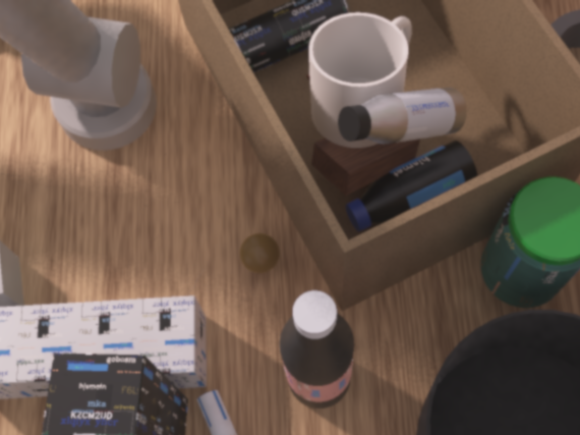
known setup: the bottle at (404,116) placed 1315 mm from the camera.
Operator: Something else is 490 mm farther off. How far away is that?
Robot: 1805 mm.
